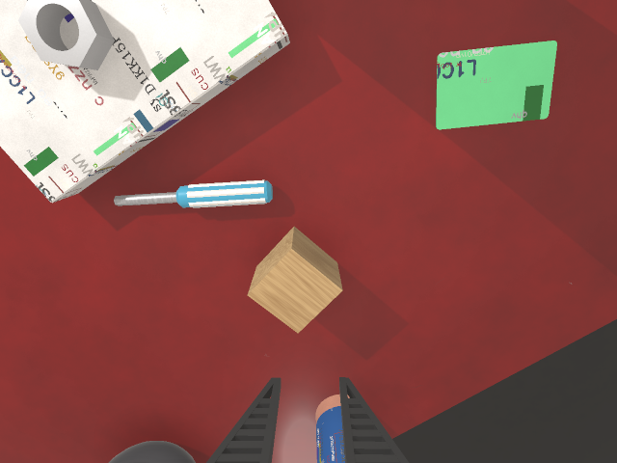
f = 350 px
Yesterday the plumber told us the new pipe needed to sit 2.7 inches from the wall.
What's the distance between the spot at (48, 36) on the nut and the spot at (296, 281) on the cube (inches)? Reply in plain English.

Around 8.7 inches, point to point.

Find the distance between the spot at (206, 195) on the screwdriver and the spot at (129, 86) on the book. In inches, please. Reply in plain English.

I'd say 3.5 inches.

